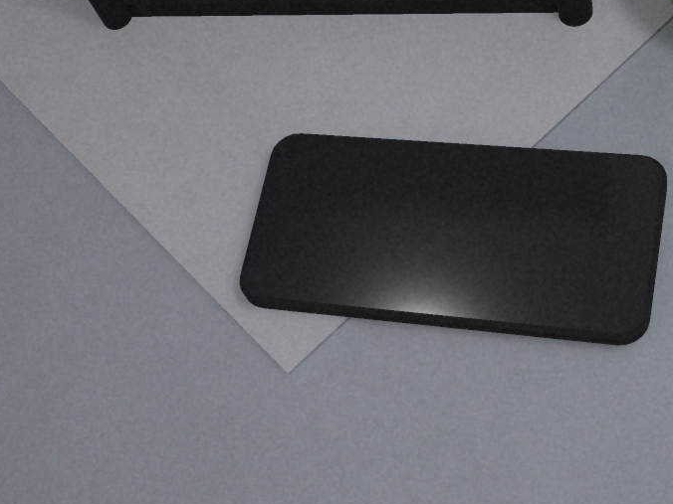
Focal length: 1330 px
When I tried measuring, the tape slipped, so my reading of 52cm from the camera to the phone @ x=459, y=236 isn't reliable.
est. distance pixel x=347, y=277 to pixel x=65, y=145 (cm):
15
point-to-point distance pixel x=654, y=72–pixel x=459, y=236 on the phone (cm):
10.4
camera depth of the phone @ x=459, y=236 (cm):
50.3
